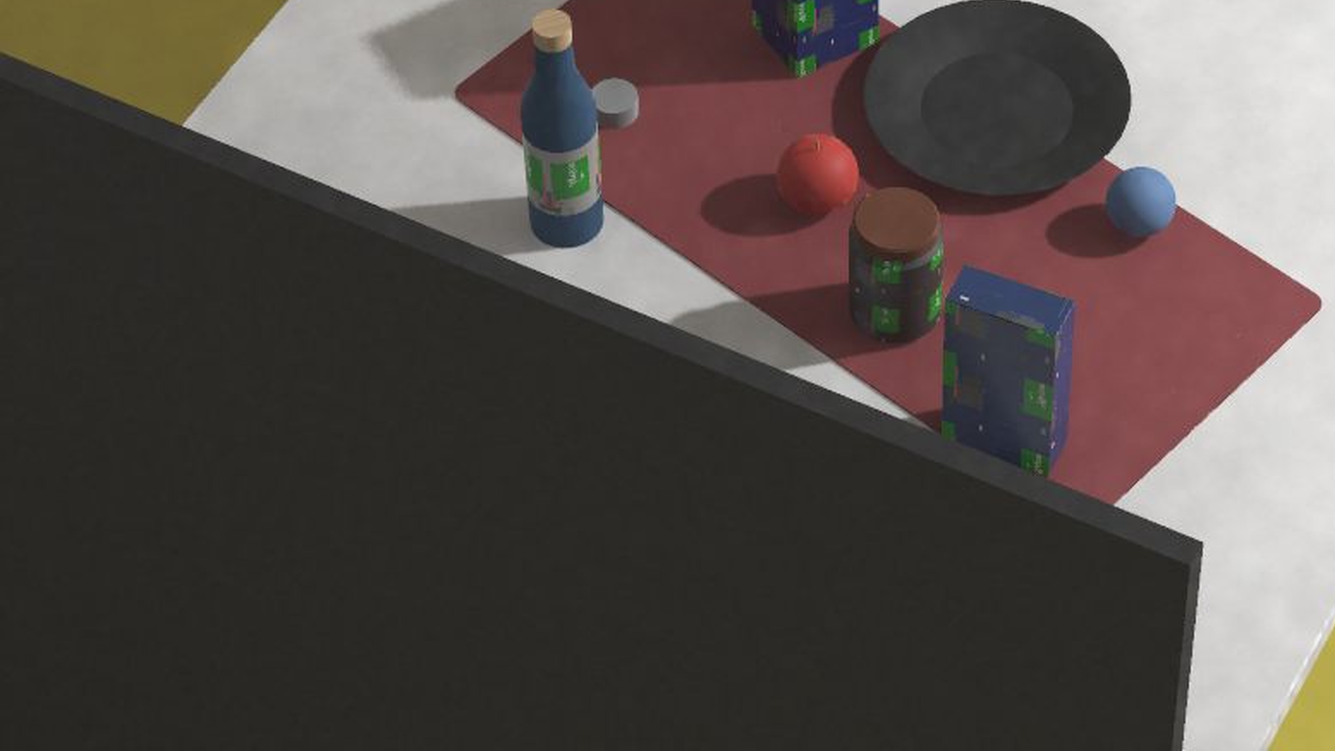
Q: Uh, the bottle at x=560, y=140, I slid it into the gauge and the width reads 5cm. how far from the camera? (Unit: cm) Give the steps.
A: True size ≈ 5.0 cm (your figure)
Edges: (523, 130), (597, 125)
Apparent size = √((597 - 523)² + (130 - 125)²) = 74 px
Focal length ≈ 4200 px
Distance = focal length · true size / apparent size = 4200 · 5.0 / 74 = 283.8 cm
